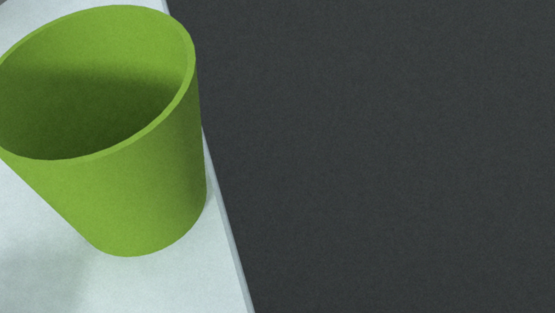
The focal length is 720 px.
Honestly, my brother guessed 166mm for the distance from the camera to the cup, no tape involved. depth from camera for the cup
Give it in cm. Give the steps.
True span: about 10.4 cm
Opposite edges: (29, 33), (205, 200)
Span in the image = sqrt((205 - 29)^2 + (200 - 33)^2) = 243 px
Distance = focal length * true span / span in the image = 720 * 10.4 / 243 = 30.8 cm
